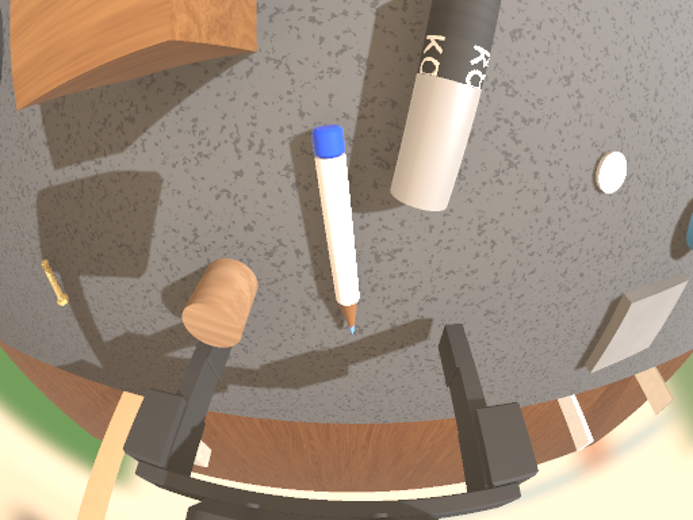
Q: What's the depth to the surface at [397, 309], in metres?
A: About 0.129 meters
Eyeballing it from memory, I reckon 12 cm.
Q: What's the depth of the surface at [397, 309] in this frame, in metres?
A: About 0.129 meters
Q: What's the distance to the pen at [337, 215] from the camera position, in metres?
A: About 0.093 meters
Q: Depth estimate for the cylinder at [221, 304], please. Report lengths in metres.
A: About 0.095 meters
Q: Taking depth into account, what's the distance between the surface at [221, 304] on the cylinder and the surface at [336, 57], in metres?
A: About 0.087 meters
